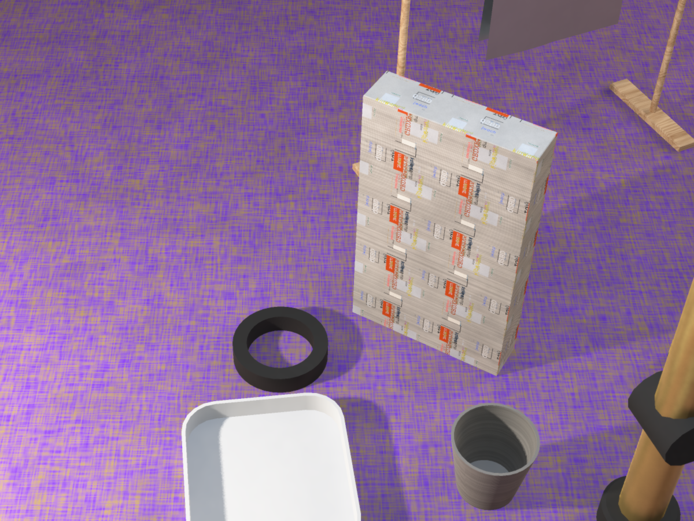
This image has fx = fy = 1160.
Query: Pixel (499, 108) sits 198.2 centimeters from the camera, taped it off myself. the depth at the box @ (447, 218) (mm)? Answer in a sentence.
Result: That's 1428 millimetres.
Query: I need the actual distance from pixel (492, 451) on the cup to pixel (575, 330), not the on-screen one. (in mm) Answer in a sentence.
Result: It comes to 264 millimetres.
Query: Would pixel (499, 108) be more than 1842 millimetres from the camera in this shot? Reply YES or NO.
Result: YES.
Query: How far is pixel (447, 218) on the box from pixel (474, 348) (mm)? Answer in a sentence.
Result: It comes to 216 millimetres.
